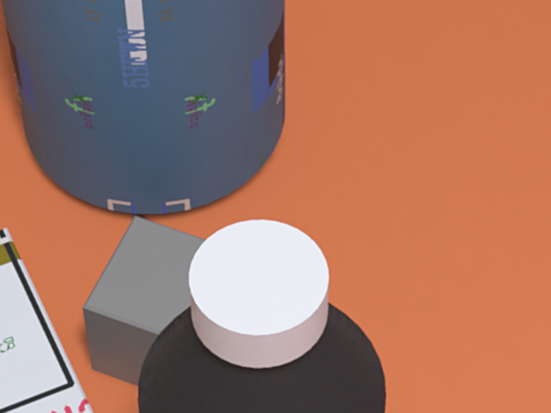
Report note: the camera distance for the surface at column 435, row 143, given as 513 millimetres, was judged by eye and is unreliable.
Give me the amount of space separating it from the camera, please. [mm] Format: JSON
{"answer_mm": 644}
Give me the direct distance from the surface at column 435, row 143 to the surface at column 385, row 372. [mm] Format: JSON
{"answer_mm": 89}
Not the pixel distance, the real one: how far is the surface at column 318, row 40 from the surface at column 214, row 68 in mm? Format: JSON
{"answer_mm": 103}
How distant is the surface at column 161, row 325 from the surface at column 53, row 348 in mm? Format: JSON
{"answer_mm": 39}
